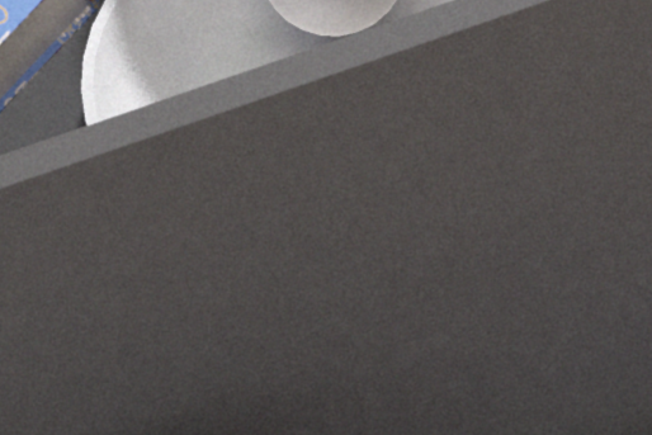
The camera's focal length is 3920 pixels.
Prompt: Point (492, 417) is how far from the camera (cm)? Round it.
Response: about 96 cm

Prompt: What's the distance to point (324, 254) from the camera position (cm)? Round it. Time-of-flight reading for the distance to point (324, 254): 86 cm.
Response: 86 cm

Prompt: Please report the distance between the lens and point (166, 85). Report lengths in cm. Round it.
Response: about 105 cm

